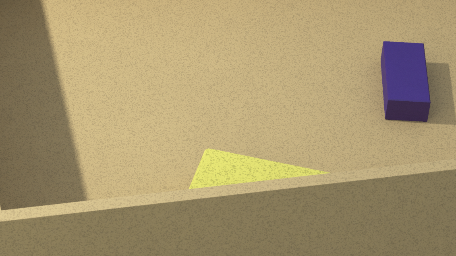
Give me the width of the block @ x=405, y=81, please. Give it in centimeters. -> Somewhere near 3.4 cm.
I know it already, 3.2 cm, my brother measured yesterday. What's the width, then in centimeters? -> 3.2 cm
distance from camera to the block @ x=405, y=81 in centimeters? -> 104.6 cm.
